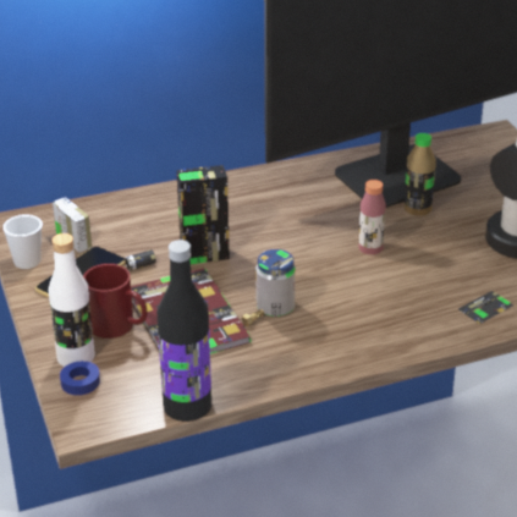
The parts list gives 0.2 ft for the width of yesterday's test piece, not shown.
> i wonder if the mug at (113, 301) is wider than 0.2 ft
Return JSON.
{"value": true}
